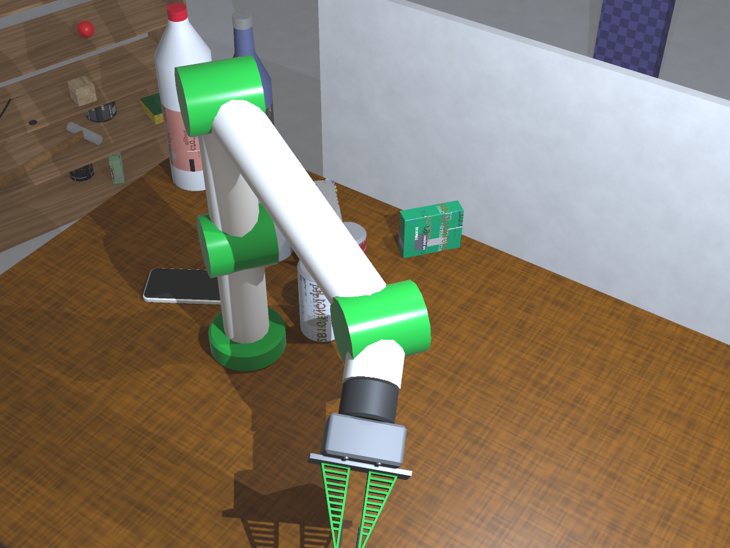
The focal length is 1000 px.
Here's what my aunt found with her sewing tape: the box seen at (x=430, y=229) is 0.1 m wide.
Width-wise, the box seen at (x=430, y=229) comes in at 0.1 m.
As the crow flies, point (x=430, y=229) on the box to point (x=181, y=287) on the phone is 0.4 m.
